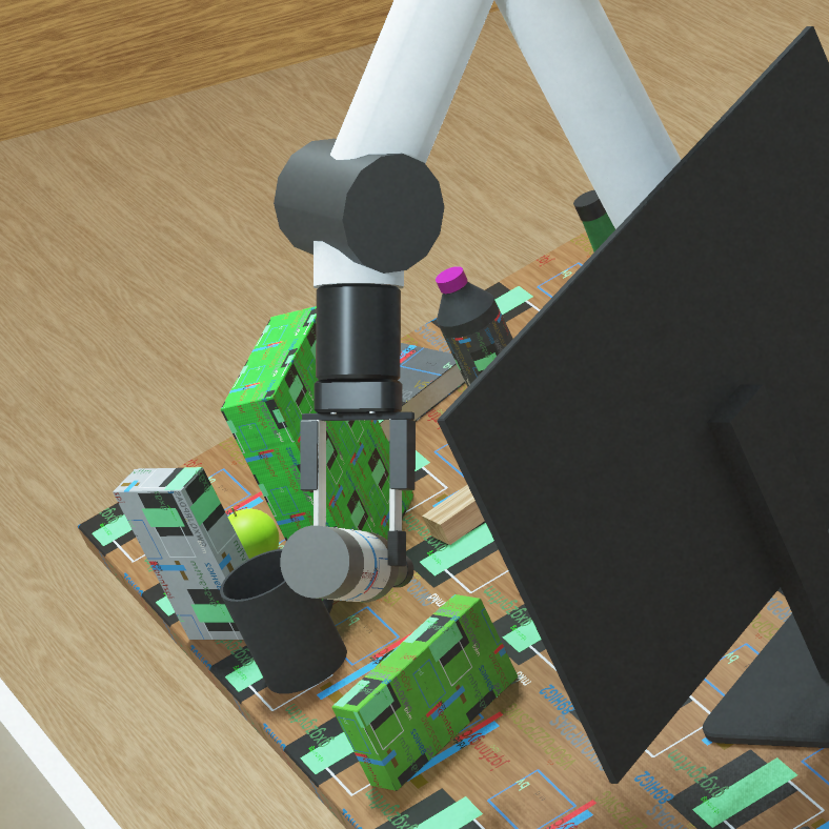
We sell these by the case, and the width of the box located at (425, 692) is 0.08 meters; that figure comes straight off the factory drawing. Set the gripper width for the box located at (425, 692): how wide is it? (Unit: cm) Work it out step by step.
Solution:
Real size = 8.0 cm, as given
There's nothing to calculate: the width is 8.0 cm.
